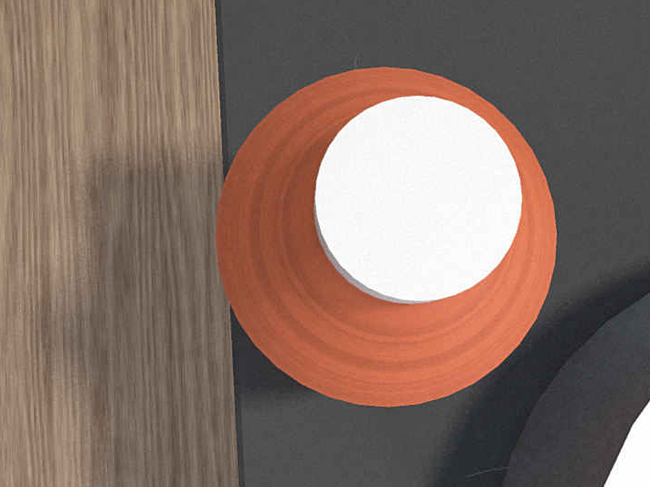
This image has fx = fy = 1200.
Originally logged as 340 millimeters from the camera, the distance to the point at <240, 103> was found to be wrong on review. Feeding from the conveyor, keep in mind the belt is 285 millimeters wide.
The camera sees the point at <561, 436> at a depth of 314 millimeters.
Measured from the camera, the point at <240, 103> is 376 millimeters away.
